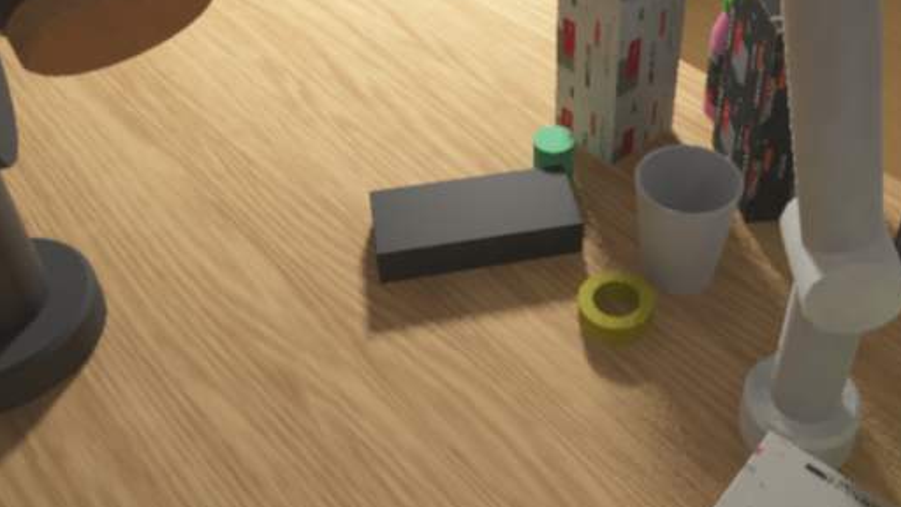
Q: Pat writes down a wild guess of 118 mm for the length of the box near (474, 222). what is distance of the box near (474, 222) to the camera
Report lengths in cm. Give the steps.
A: Actual size ≈ 14.4 cm
Edge pixels: (375, 237), (577, 208)
Size in pixels = √((577 − 375)² + (237 − 208)²) = 204 px
Focal length ≈ 980 px
Distance from the camera = focal length × actual size ÷ size in pixels = 980 × 14.4 ÷ 204 = 69.2 cm
